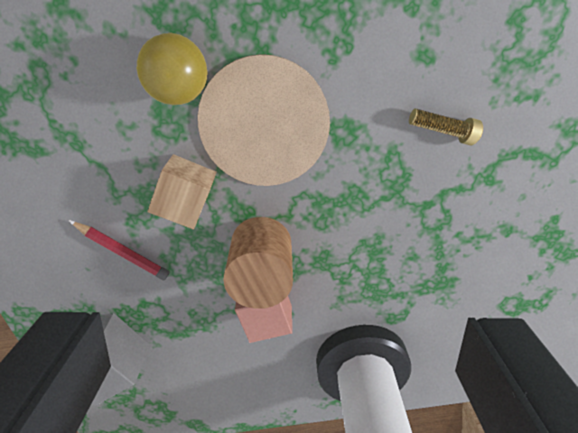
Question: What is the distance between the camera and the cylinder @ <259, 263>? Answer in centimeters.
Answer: 29.2 centimeters

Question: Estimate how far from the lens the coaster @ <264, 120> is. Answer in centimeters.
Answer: 29.4 centimeters

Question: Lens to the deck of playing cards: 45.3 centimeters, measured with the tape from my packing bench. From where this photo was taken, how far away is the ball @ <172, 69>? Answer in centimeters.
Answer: 24.1 centimeters

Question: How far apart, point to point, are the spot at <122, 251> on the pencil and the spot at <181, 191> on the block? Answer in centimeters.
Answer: 9.3 centimeters

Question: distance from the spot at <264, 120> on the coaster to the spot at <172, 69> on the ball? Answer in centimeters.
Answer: 7.5 centimeters

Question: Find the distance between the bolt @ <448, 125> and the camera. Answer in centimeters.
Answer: 28.8 centimeters

